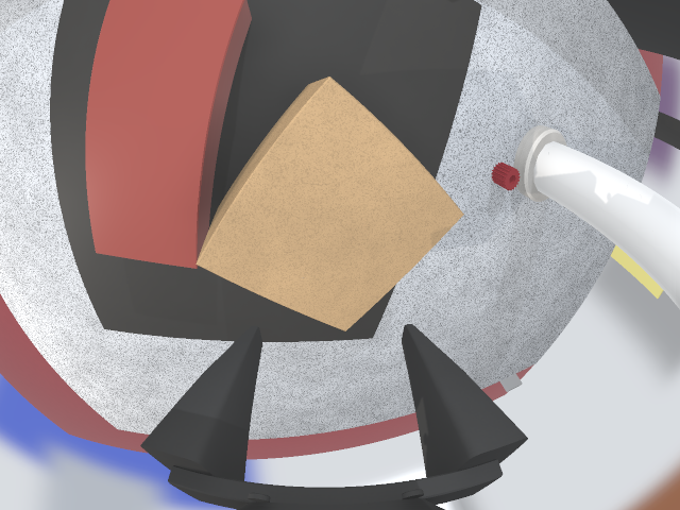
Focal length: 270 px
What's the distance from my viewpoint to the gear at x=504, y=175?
Roughly 21.9 centimetres.
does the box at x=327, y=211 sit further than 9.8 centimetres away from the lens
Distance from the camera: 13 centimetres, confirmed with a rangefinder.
yep
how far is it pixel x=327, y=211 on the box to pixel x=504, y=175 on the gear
Straight line: 19.3 centimetres.
